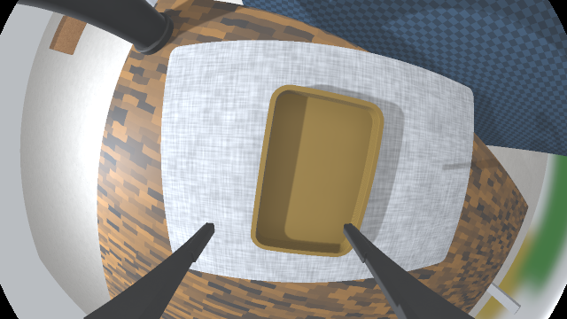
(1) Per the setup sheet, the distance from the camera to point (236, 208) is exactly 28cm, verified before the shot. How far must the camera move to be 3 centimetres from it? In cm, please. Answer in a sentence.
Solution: That comes to 25 centimetres.
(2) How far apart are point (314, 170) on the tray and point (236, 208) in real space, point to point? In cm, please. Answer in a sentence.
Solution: I get 13 centimetres.
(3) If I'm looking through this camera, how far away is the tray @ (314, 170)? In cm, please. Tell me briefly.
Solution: Depth: 27 centimetres.
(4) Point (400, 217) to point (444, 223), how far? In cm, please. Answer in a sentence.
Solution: I get 13.6 centimetres.
